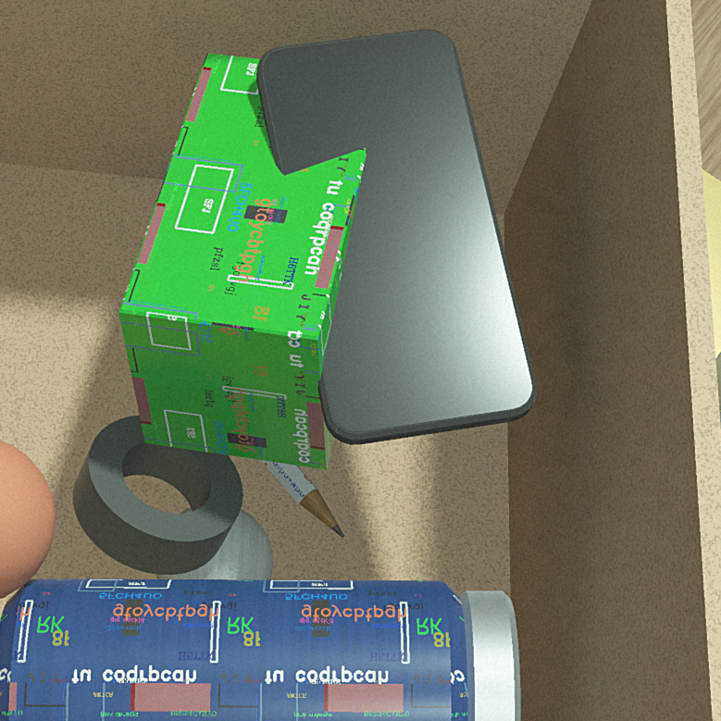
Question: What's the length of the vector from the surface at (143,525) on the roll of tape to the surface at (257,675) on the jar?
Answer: 4.5 inches

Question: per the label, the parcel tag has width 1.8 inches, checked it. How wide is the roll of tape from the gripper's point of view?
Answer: 2.1 inches

